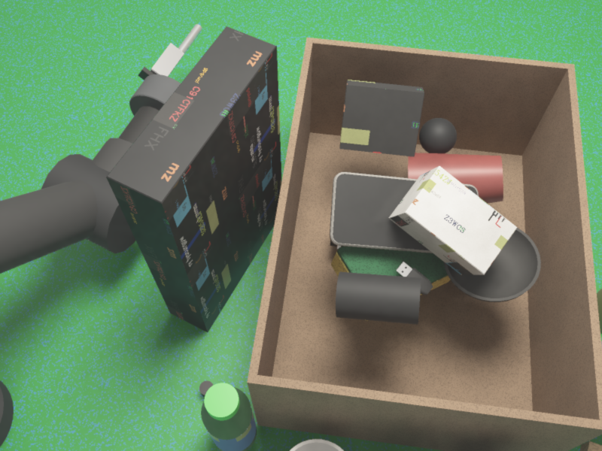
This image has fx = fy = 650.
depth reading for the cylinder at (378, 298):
23.3 inches.
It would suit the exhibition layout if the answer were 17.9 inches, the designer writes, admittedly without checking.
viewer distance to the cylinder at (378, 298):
23.3 inches.
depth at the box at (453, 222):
23.5 inches.
